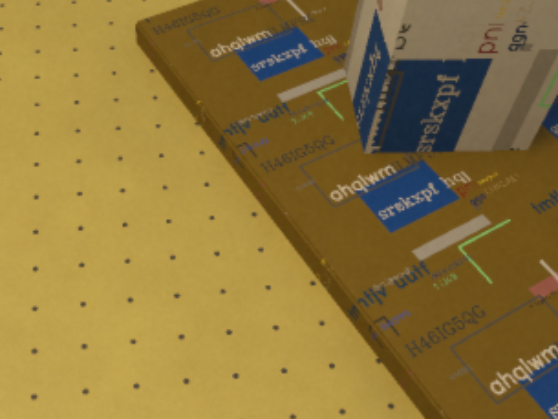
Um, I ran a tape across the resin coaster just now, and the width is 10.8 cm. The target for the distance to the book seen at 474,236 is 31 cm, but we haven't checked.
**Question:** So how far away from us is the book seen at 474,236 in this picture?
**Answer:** 27.3 cm

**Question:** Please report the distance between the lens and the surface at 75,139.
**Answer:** 29.7 cm

